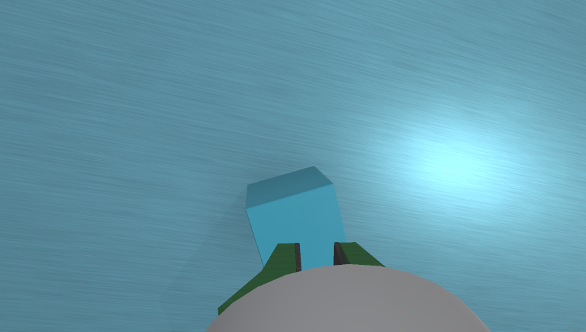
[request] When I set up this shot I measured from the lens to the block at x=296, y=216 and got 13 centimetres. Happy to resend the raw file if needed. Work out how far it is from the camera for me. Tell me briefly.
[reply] According to the information above, 13 centimetres.
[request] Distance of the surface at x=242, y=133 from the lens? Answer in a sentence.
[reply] The depth is 16 centimetres.
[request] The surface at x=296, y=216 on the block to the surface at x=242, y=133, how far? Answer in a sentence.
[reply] I get 6 centimetres.
